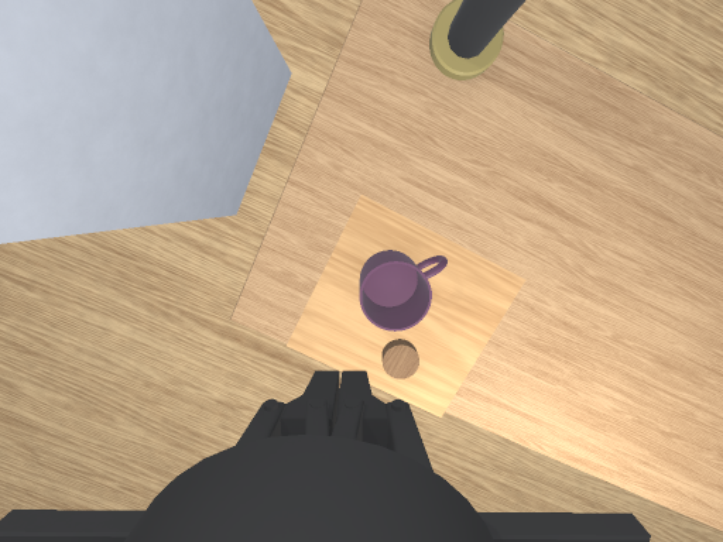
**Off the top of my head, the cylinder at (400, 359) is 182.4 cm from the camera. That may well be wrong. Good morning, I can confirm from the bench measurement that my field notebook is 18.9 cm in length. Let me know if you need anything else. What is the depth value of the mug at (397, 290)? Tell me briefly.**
Estimated at 51.5 cm.

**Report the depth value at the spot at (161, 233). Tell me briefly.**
136.3 cm from the camera.

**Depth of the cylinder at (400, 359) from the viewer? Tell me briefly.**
Looks like 51.7 cm.

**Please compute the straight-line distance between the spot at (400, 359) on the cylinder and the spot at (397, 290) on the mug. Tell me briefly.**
Estimated: 10.3 cm.

